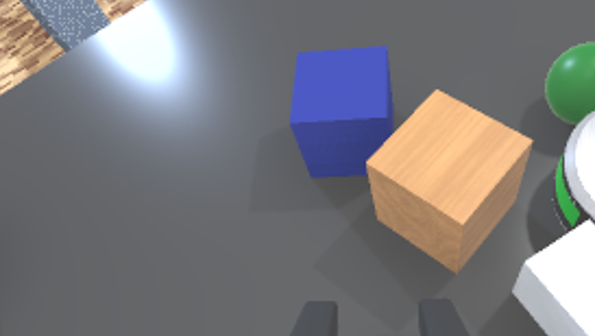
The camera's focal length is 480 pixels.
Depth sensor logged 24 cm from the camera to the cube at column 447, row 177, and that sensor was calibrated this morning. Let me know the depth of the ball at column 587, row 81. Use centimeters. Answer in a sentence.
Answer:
The camera sees the ball at column 587, row 81 at a depth of 27.4 cm.
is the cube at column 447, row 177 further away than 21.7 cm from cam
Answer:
Yes.
